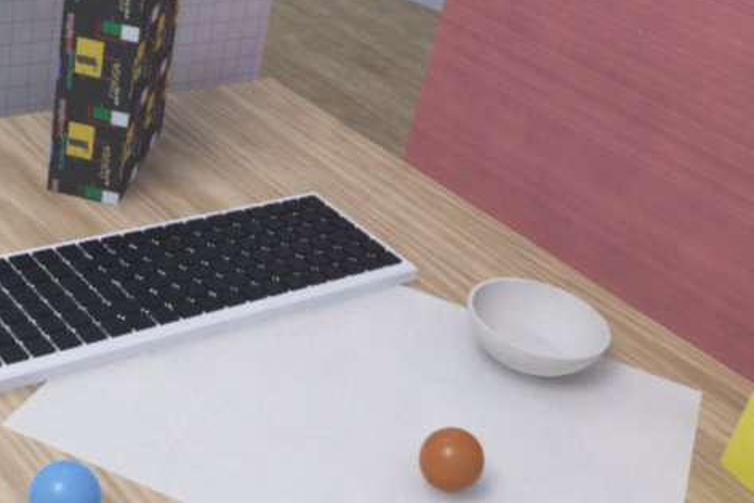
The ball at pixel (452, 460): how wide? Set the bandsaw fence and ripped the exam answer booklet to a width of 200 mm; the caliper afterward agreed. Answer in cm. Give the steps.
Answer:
Distance from the camera ≈ 72.4 cm
Opposite edges: (423, 473), (479, 445)
Size in pixels = √((479 - 423)² + (473 - 445)²) = 63 px
Focal length ≈ 1220 px
Physical size = distance from the camera · size in pixels / focal length = 72.4 · 63 / 1220 = 3.7 cm
